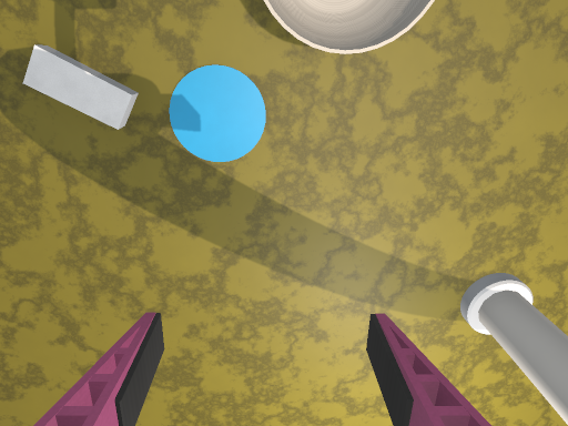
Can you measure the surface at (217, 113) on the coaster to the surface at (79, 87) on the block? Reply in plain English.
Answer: Looks like 131 mm.
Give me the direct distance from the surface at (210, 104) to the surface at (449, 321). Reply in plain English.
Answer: Around 436 mm, point to point.
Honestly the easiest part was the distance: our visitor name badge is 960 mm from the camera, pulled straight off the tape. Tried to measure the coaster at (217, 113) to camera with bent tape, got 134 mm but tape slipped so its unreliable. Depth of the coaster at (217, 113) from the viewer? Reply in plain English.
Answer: It's 365 mm away.
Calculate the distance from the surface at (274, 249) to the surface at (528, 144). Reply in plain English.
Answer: Roughly 321 mm in a straight line.
